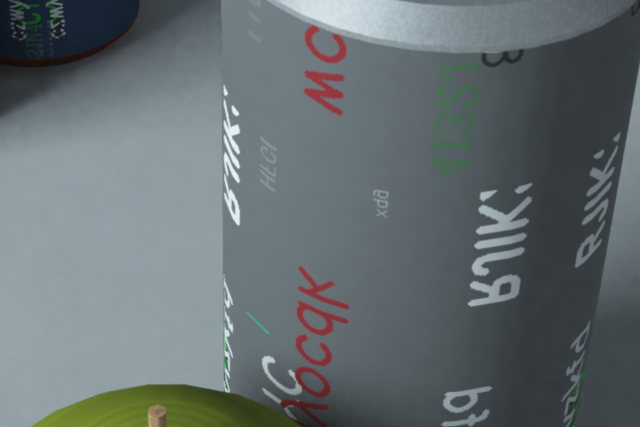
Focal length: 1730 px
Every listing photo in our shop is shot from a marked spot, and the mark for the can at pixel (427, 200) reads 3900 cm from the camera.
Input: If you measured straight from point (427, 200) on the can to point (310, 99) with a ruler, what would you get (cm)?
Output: approx 2.3 cm
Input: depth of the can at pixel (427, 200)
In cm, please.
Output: I think there's been a mix-up: it looks like 25.3 cm, not 3900 cm.
